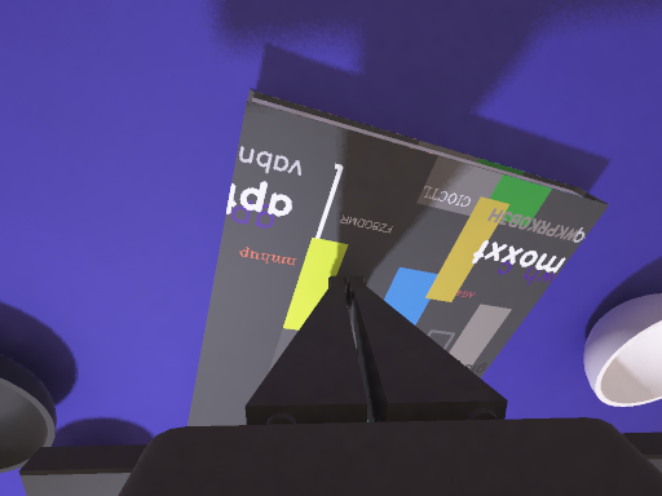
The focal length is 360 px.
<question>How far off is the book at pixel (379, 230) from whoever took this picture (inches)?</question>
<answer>5.6 inches</answer>
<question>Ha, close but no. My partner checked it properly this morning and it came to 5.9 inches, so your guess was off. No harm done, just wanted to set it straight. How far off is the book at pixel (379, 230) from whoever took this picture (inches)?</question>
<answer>5.9 inches</answer>
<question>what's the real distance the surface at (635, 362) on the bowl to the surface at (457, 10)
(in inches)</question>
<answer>10.1 inches</answer>
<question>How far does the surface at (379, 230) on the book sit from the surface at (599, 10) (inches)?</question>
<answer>4.6 inches</answer>
